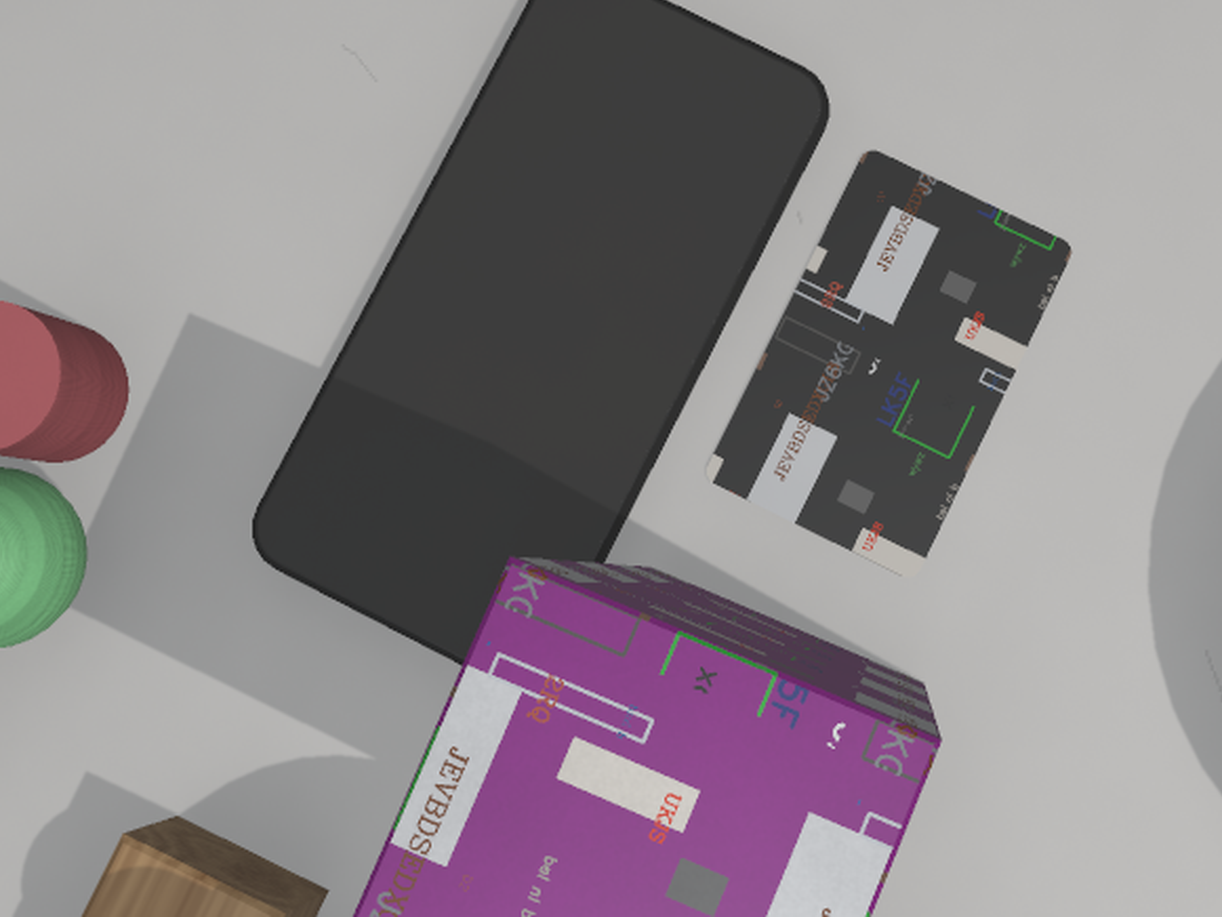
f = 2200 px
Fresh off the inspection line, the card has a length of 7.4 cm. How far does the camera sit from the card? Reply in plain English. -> It's 43.9 cm away.
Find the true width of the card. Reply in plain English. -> 4.7 cm
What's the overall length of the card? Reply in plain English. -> 7.4 cm.
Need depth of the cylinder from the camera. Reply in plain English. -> Depth: 40.4 cm.
